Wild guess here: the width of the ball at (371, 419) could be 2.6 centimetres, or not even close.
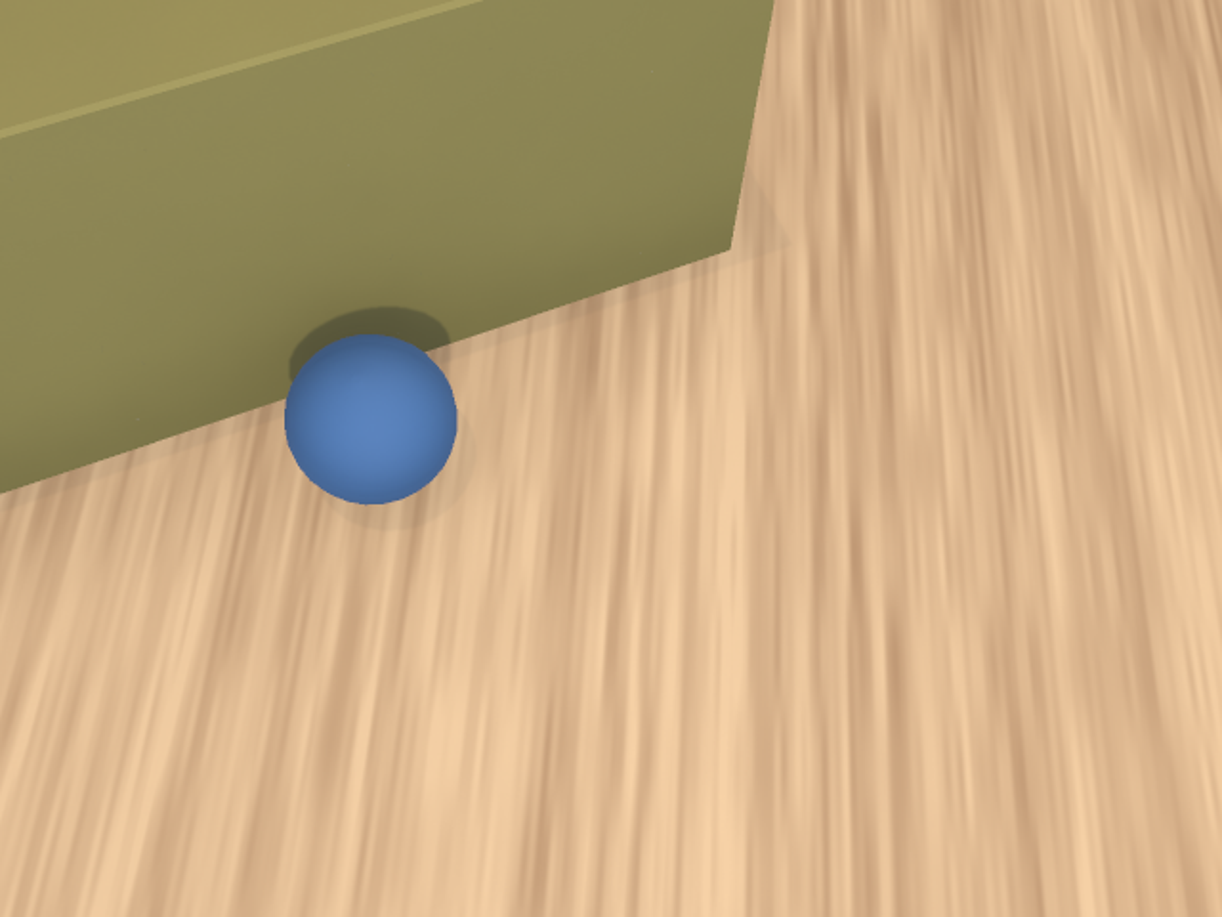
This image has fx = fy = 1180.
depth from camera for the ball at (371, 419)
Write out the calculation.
Actual span: about 3.3 cm
Edge pixels: (285, 419), (457, 419)
Apparent span = 457 - 285 = 172 px
Distance = focal length * actual span / apparent span = 1180 * 3.3 / 172 = 22.6 cm
